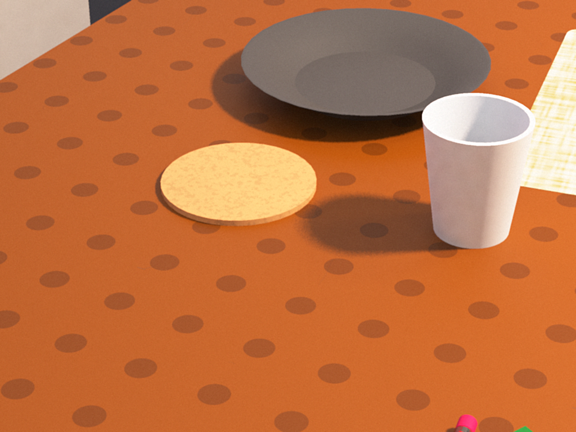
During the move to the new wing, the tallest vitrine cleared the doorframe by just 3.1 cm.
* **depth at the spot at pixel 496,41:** 117.5 cm
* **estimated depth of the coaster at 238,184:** 97.6 cm
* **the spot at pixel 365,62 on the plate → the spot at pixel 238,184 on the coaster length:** 20.6 cm
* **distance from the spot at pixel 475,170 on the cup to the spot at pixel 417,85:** 23.4 cm
